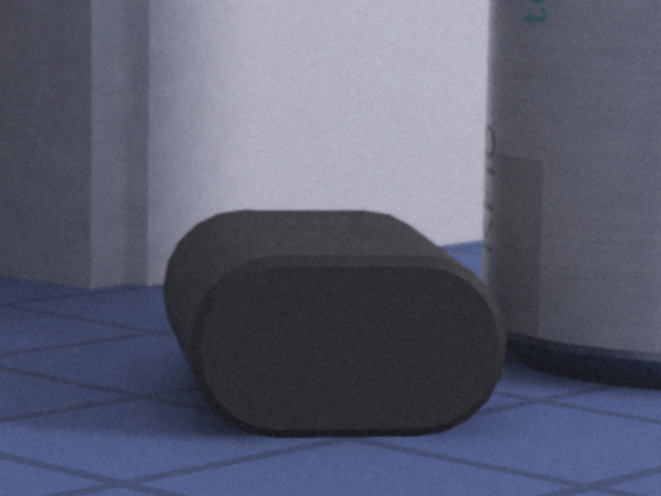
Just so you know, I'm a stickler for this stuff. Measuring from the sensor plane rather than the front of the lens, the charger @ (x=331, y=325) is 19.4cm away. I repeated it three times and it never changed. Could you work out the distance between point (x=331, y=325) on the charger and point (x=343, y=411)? 0.7cm
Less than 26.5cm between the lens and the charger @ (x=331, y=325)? yes
